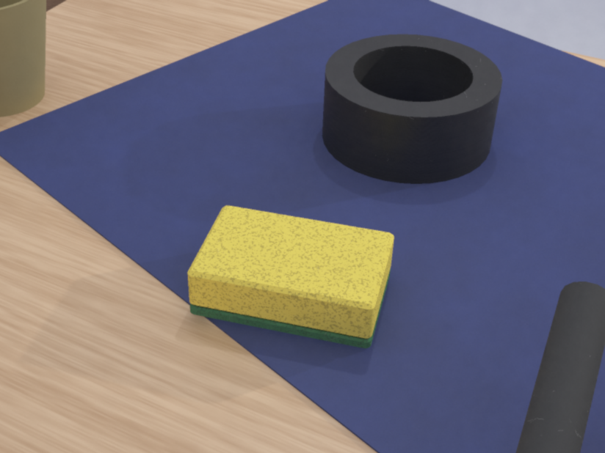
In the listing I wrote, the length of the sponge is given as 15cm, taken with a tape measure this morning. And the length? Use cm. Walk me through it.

Real size ≈ 15.0 cm (your figure)
No estimate is needed, so the answer is 15.0 cm.
